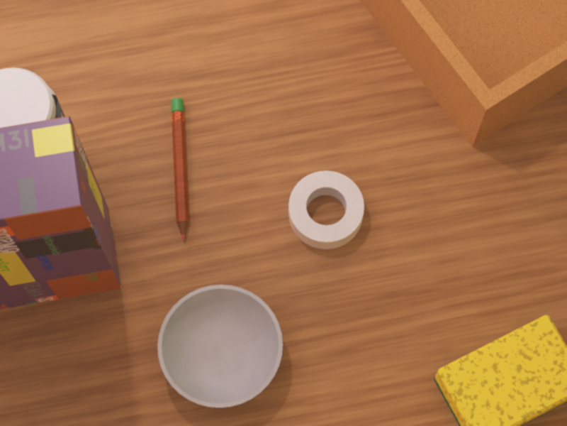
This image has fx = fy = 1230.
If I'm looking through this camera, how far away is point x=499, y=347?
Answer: 36.3 inches
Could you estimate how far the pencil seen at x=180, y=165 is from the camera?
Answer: 39 inches
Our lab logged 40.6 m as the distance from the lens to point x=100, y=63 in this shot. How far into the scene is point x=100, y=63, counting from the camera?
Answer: It looks closer to 40.6 inches, so I'd double-check that 40.6 m.
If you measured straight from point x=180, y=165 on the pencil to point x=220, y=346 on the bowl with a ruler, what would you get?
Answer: 5.9 inches
